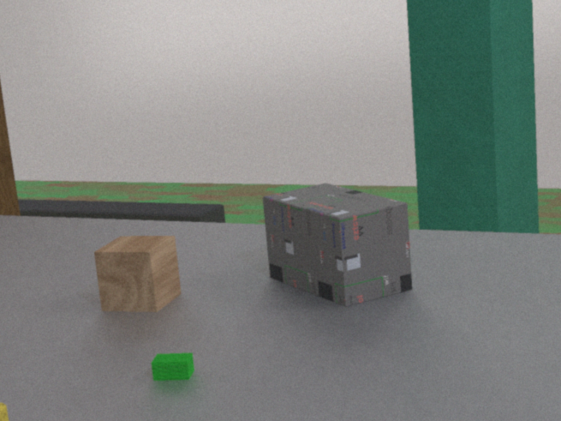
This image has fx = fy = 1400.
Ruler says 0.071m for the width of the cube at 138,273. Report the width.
0.071m
